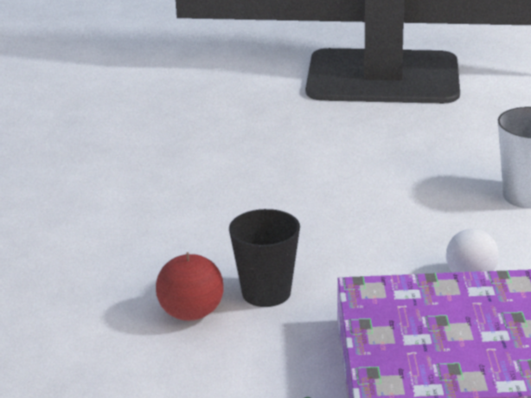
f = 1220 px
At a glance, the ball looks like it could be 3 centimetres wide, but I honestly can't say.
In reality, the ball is 5 centimetres wide.
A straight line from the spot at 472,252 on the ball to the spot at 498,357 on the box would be 19 centimetres long.
